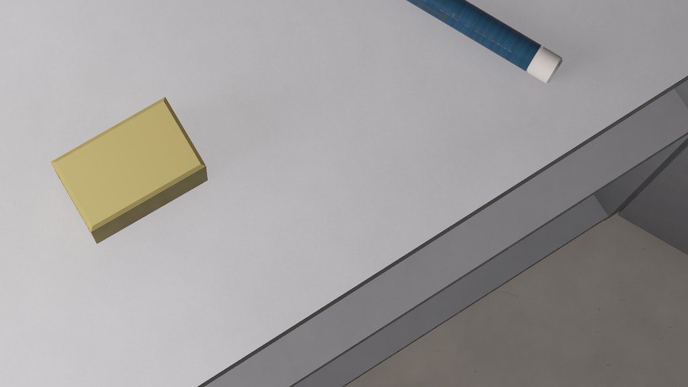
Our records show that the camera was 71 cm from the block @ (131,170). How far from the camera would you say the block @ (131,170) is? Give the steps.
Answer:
Distance ≈ 71.0 cm (as stated)
No estimate is needed, so the answer is 71.0 cm.
